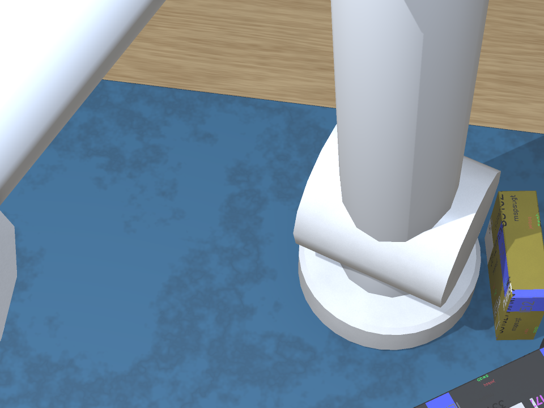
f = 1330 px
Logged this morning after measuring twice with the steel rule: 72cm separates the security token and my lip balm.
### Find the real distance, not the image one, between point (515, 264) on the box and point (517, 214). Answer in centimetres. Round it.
4

